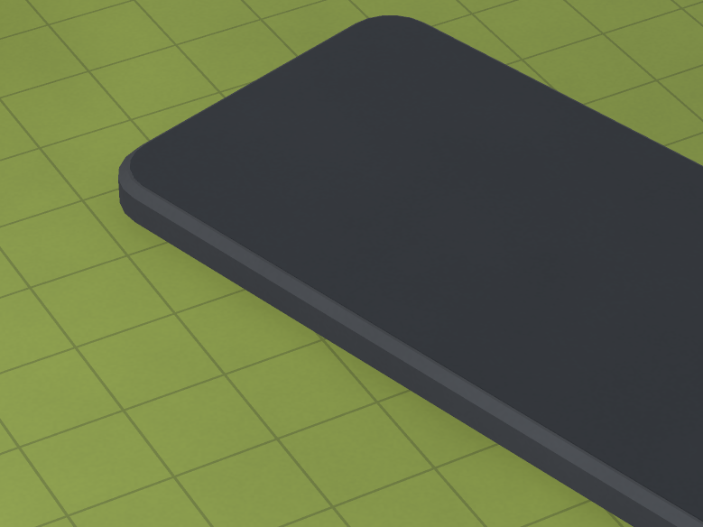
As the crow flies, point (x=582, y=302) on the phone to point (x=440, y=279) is 2.3 centimetres.
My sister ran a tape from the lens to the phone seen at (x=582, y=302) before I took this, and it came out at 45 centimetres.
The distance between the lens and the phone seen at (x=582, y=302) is 45 centimetres.
